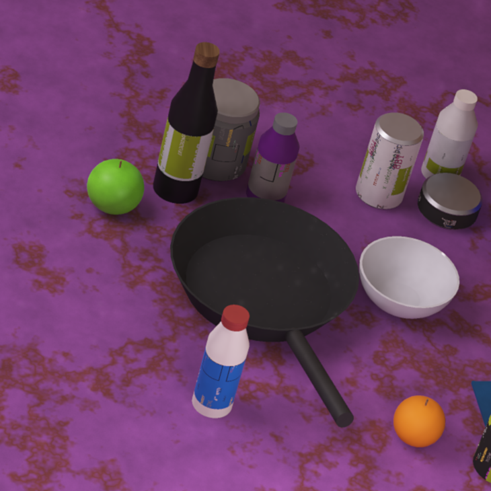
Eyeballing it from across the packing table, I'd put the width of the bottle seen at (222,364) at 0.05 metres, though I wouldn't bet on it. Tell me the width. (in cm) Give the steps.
Depth ≈ 228.2 cm
Edge pixels: (203, 355), (242, 366)
Span in the image = √((242 - 203)² + (366 - 355)²) = 41 px
Focal length ≈ 1990 px
Physical span = depth · span in the image / focal length = 228.2 · 41 / 1990 = 4.7 cm
